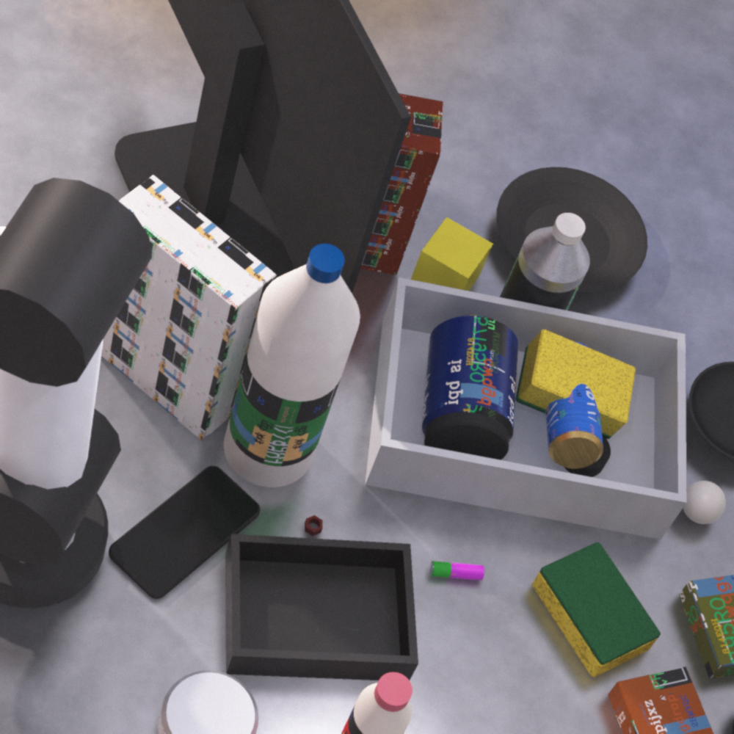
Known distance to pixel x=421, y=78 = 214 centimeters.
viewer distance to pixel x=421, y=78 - 214 centimeters.
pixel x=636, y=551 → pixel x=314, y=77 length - 57 centimeters.
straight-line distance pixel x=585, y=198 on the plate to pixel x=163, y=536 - 64 centimeters.
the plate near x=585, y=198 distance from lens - 208 centimeters.
